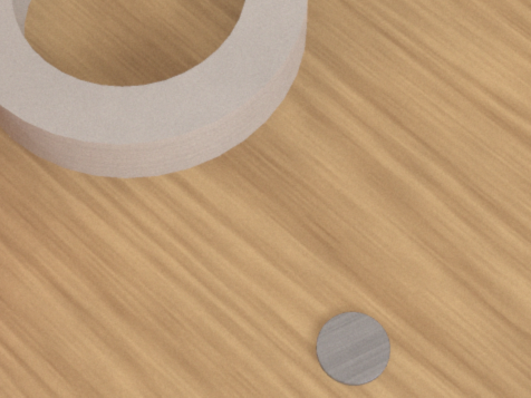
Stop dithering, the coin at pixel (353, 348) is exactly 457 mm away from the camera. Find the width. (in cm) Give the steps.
Depth = 45.7 cm, as given
Endpoints: (316, 348), (389, 348)
Size in the image = 389 - 316 = 73 px
Focal length: about 1290 px
Actual size = depth * size in the image / focal length = 45.7 * 73 / 1290 = 2.6 cm
